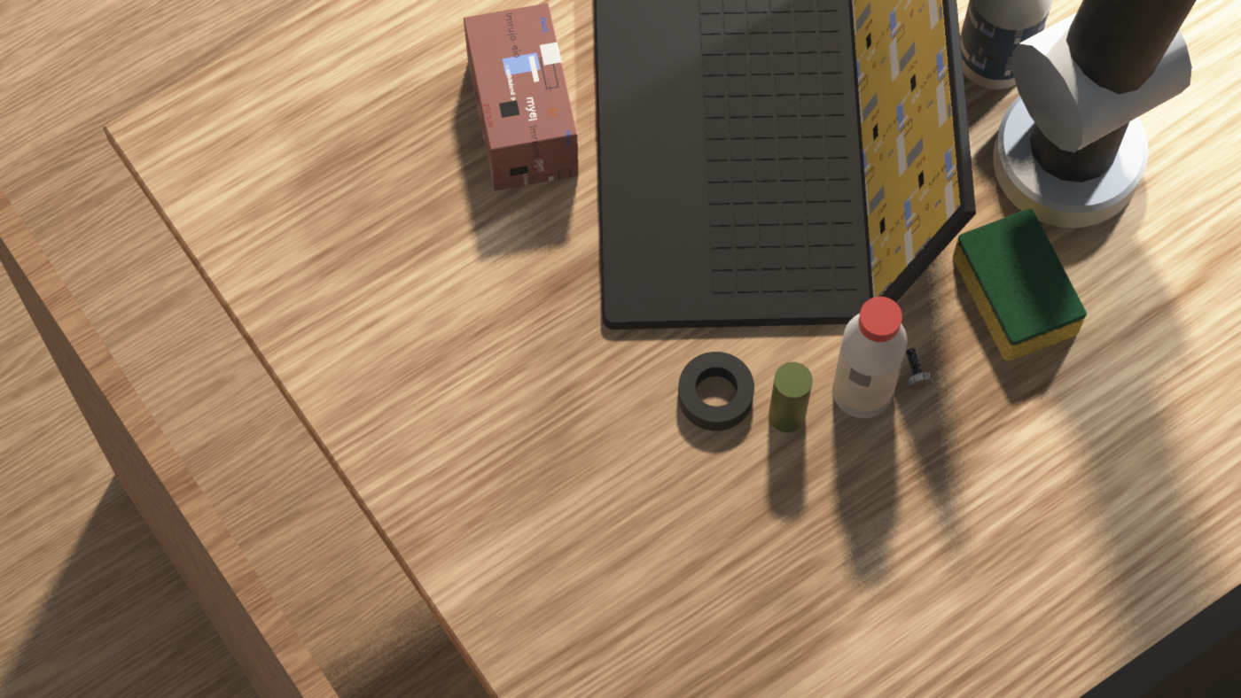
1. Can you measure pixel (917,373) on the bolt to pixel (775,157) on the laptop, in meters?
0.21 meters
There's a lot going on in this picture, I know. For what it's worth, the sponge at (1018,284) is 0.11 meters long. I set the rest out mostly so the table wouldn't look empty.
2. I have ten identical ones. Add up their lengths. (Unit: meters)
1.1 meters
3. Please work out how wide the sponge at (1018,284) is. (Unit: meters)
0.07 meters
